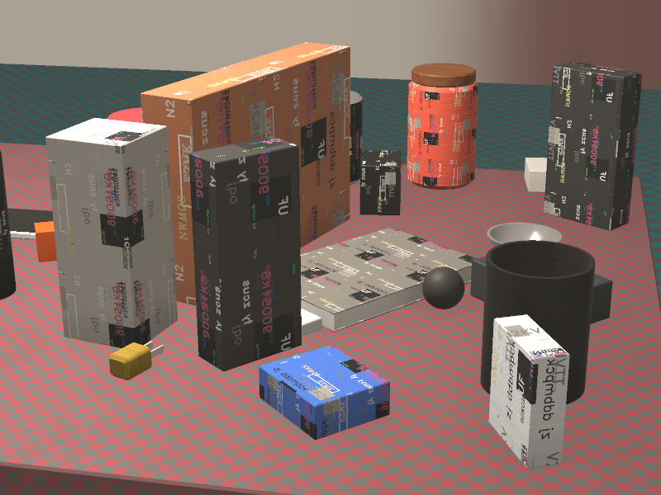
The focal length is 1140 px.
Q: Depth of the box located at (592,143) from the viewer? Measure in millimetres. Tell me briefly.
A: Looks like 1264mm.
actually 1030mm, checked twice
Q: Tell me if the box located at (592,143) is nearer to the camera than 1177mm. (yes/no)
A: yes
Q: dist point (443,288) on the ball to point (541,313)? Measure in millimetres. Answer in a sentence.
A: It comes to 158mm.
